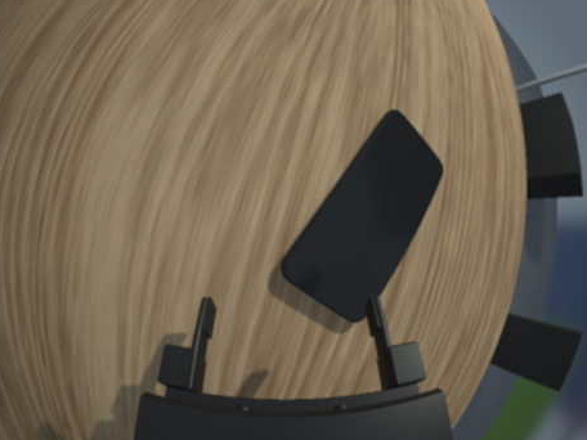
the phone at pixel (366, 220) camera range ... 6.1 in
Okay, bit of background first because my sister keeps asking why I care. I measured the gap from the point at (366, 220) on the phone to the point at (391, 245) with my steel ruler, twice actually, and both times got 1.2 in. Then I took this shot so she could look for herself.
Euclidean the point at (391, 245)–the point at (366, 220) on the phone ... 1.2 in
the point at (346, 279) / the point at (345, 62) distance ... 6.9 in
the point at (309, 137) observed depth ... 6.2 in
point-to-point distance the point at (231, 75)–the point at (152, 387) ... 9.2 in
